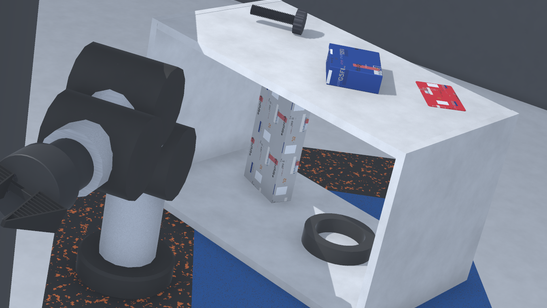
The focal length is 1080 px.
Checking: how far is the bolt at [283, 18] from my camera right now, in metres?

1.62 metres

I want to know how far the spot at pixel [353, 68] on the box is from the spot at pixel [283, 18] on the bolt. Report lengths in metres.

0.2 metres

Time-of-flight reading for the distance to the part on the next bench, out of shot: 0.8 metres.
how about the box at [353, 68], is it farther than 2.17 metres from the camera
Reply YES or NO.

NO

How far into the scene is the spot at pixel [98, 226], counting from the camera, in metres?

1.57 metres

